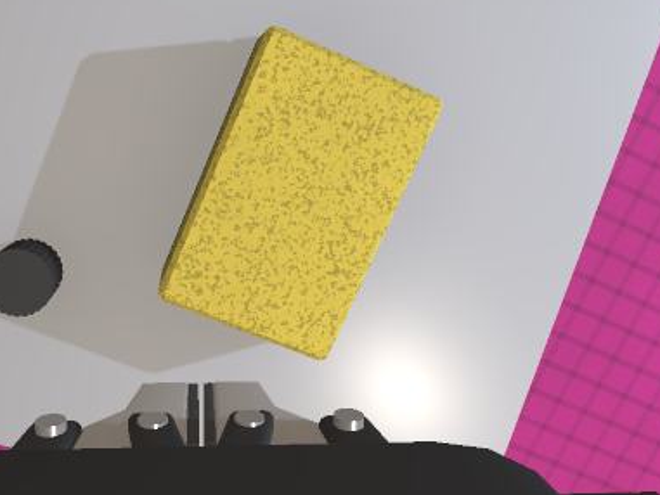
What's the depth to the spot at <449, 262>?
~26.7 cm
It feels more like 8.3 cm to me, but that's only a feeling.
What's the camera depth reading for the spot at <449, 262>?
~26.7 cm
